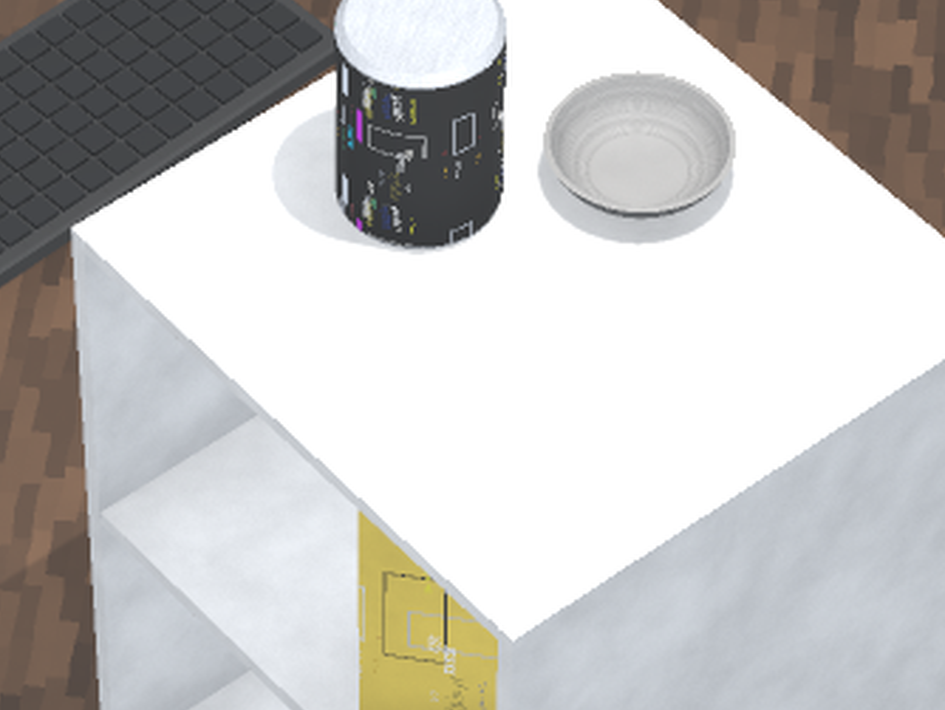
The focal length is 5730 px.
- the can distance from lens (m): 2.4
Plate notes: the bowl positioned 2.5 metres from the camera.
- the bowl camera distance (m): 2.5
